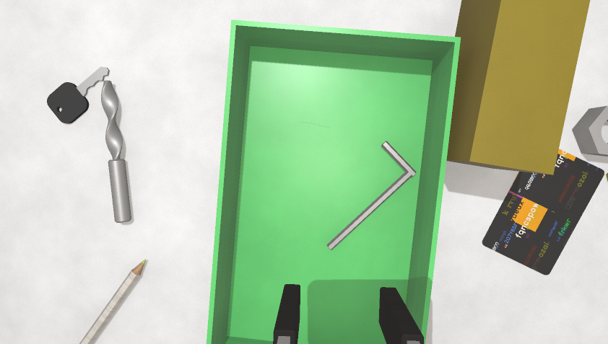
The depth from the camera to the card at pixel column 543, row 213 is 26.6 cm.
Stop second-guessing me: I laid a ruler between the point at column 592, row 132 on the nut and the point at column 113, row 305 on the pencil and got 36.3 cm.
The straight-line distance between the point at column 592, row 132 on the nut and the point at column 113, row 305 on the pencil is 36.3 cm.
